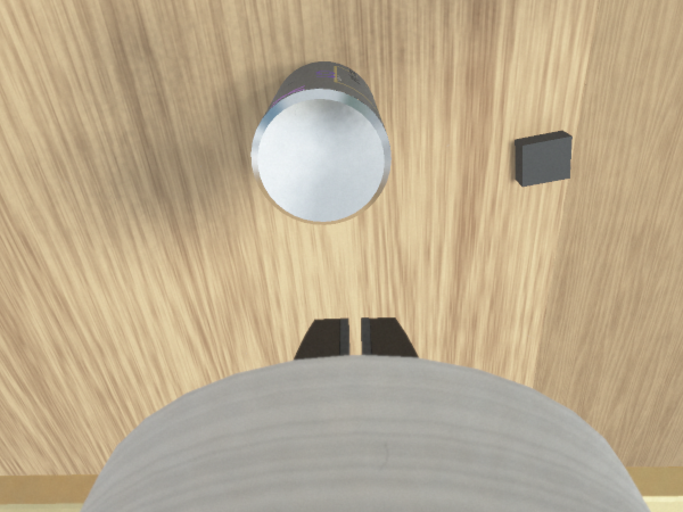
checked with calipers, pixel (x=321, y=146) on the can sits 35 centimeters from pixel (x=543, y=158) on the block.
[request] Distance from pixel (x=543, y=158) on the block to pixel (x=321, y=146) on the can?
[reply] Between pixel (x=321, y=146) on the can and pixel (x=543, y=158) on the block, the distance is 35 centimeters.
